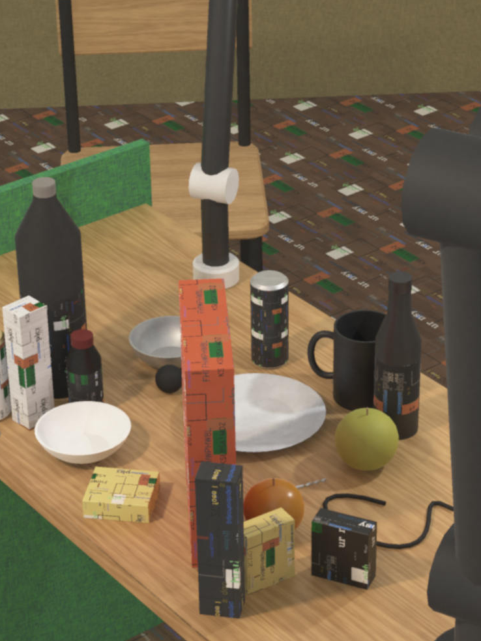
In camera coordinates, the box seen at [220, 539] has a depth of 2.17 metres.
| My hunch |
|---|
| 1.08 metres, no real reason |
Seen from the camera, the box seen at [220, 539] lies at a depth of 2.17 metres.
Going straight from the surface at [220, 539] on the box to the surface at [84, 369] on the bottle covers 0.46 metres.
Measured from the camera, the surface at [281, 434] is 2.54 metres away.
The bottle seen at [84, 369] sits 2.54 metres from the camera.
